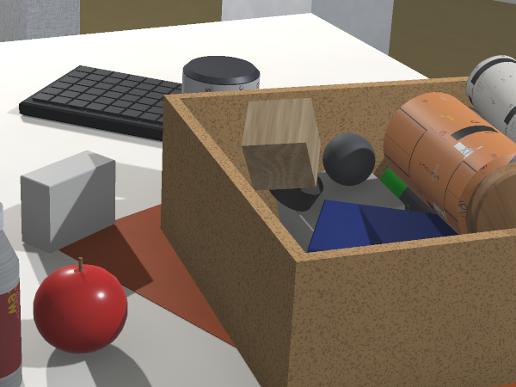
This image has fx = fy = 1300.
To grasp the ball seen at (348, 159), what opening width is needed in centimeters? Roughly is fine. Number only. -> 4
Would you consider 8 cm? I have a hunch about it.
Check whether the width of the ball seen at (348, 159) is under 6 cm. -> yes
